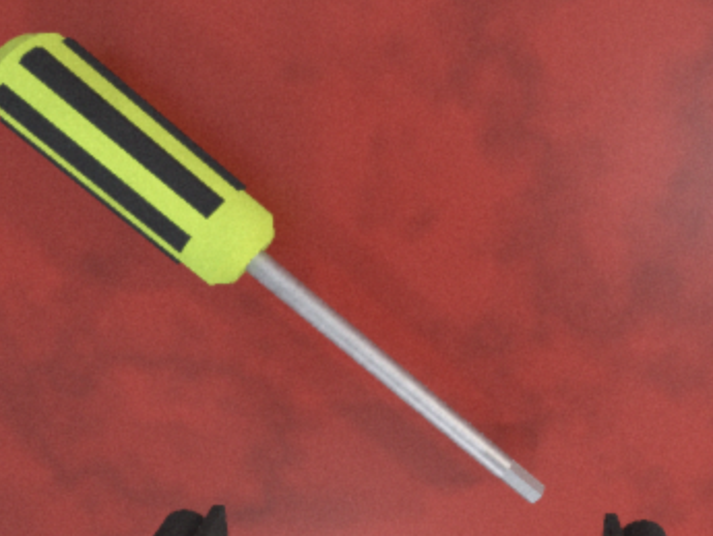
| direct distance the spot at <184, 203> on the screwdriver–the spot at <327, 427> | 5.9 centimetres |
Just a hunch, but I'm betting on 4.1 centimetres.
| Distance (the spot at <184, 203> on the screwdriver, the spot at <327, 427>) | 5.9 centimetres |
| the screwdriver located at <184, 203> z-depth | 12.7 centimetres |
